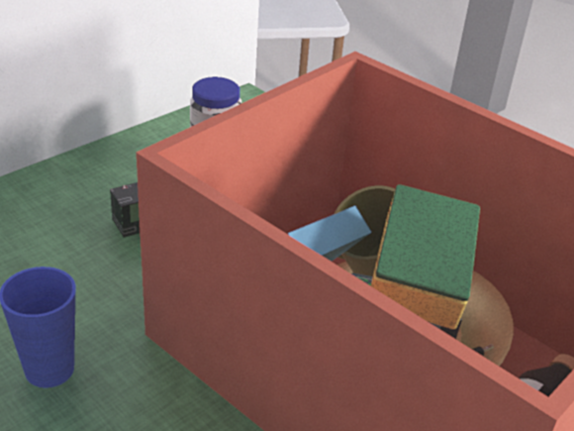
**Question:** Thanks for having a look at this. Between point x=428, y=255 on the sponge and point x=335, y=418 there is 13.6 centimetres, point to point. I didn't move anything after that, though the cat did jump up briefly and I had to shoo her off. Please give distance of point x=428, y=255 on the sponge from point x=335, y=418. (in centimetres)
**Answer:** 13.6

